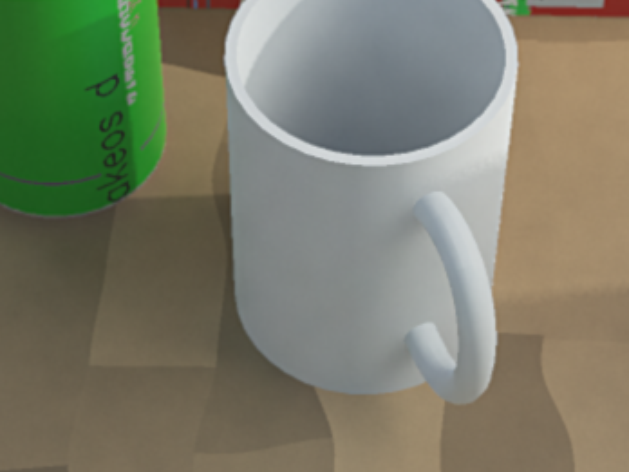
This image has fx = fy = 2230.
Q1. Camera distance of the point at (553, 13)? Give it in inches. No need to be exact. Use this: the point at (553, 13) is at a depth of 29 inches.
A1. The point at (553, 13) is at a depth of 29 inches.

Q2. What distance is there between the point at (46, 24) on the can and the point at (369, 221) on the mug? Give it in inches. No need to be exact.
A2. Straight-line distance, the point at (46, 24) on the can to the point at (369, 221) on the mug: 4 inches.

